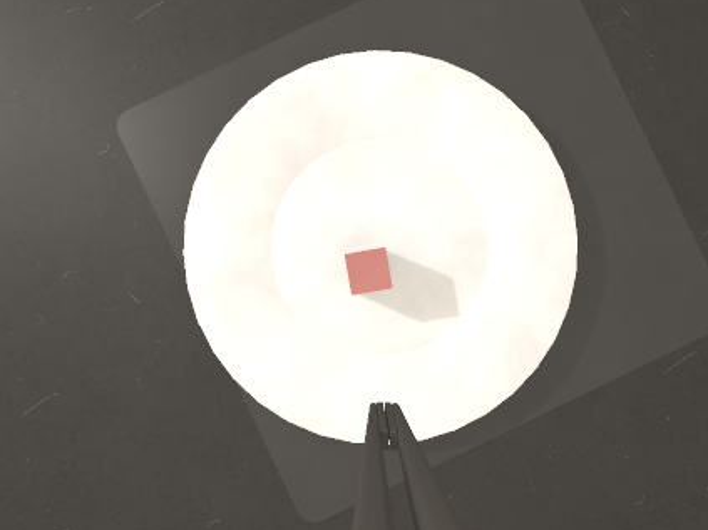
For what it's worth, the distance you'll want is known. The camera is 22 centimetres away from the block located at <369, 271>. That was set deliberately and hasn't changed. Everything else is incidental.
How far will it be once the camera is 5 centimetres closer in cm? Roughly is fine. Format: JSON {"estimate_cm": 17}
